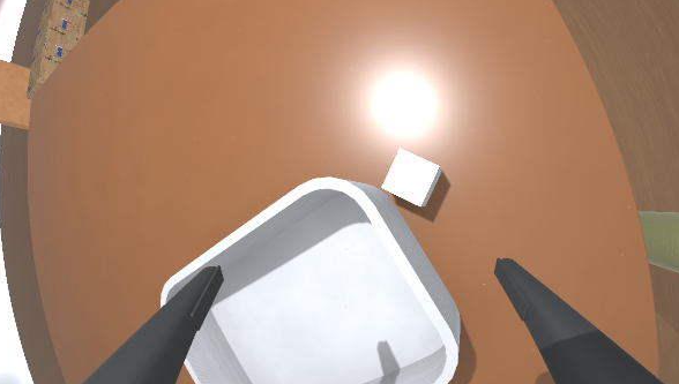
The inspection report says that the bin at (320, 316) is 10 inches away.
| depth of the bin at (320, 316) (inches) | 10 |
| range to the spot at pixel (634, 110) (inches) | 30.2 |
